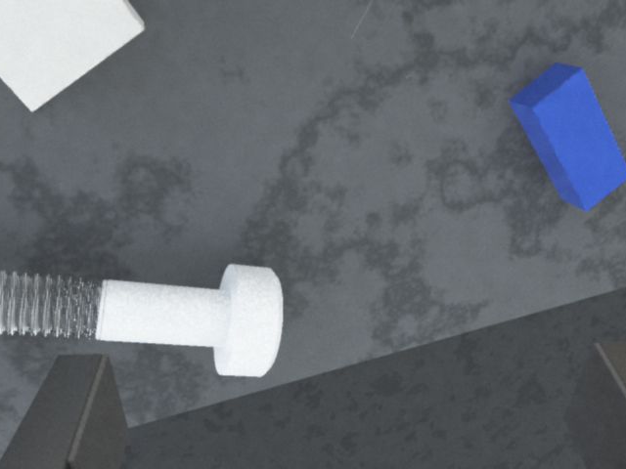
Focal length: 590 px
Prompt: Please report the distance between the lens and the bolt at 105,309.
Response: I'd say 181 millimeters.

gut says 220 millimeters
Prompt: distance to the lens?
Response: Roughly 181 millimeters.

